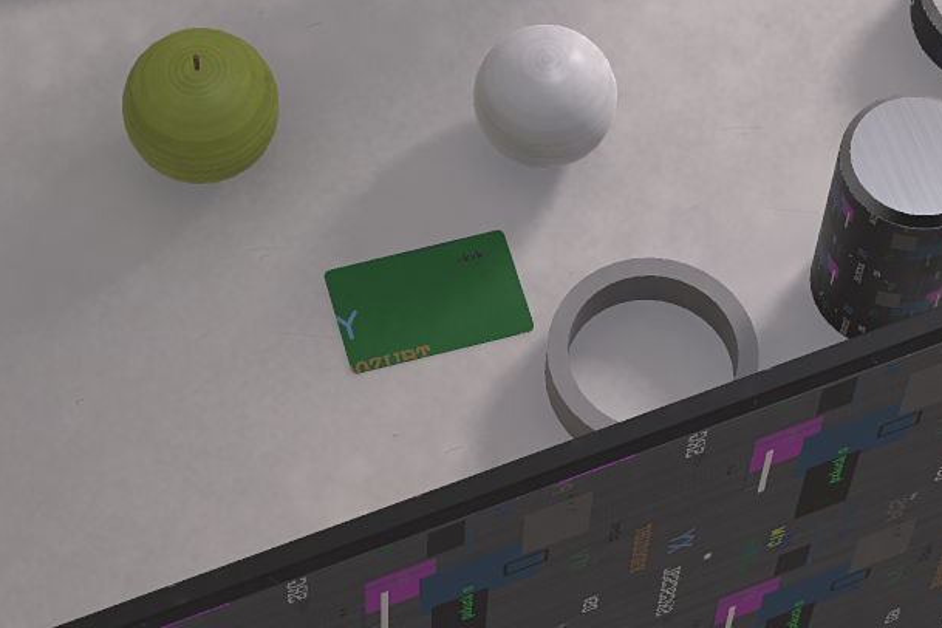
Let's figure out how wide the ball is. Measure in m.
0.06

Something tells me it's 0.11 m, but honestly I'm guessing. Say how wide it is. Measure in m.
0.06

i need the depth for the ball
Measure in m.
1.44

